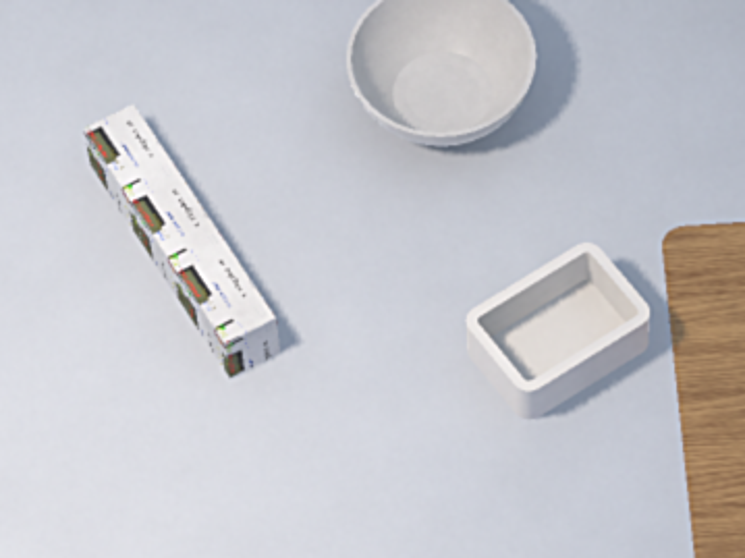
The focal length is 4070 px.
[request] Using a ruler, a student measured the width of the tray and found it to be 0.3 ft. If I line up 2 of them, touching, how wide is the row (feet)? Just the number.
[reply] 0.6
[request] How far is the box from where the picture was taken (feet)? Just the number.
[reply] 7.2
